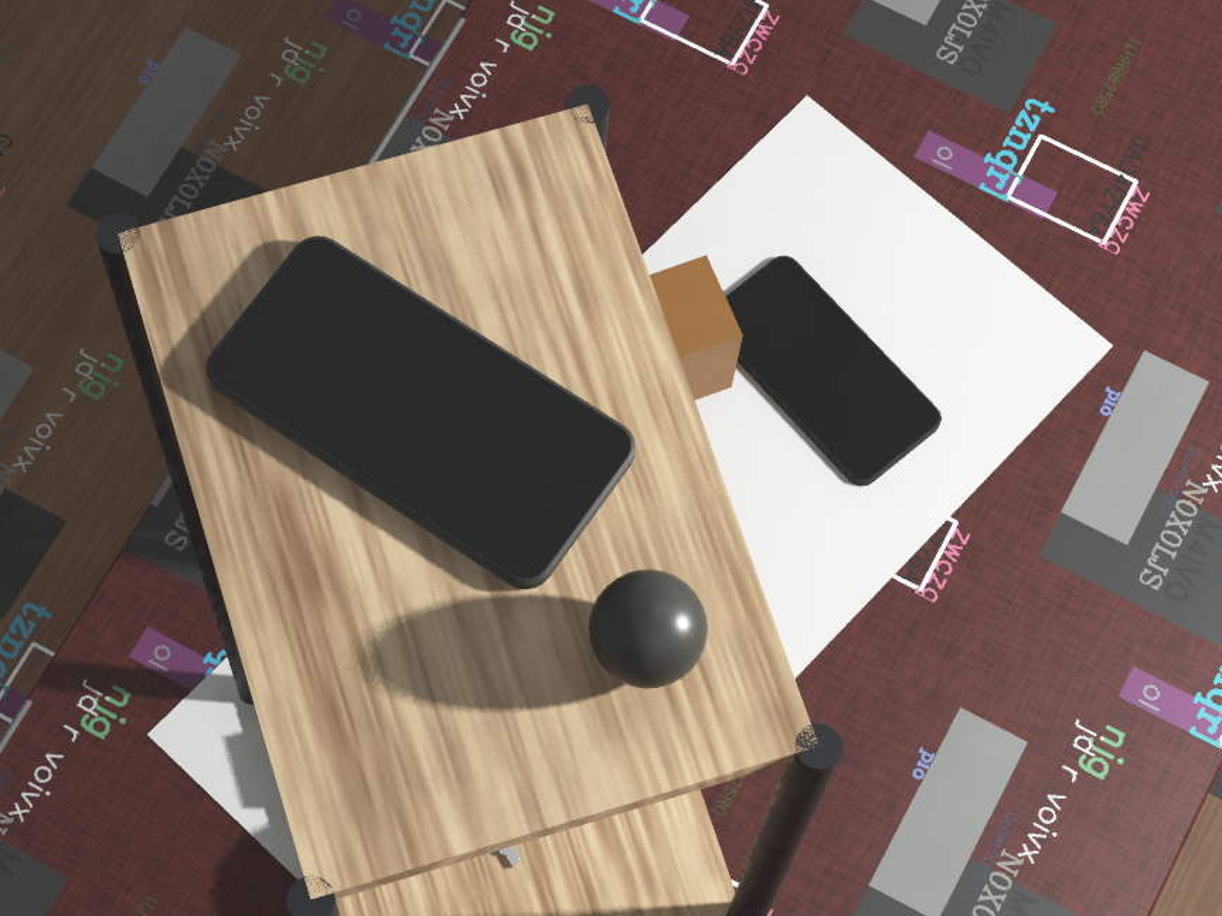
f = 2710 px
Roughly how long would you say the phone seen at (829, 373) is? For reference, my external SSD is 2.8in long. 6in
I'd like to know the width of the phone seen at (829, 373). 2.9in
